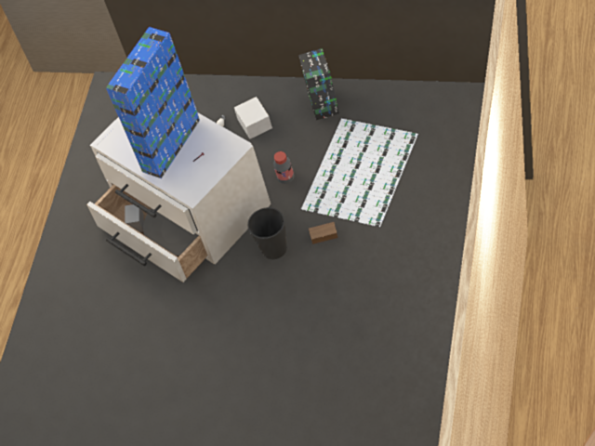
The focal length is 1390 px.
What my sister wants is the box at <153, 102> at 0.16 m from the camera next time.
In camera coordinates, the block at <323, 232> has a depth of 3.41 m.
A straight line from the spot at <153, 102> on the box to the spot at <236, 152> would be 0.26 m long.
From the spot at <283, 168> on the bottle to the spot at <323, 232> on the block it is 0.21 m.
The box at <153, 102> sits 3.17 m from the camera.
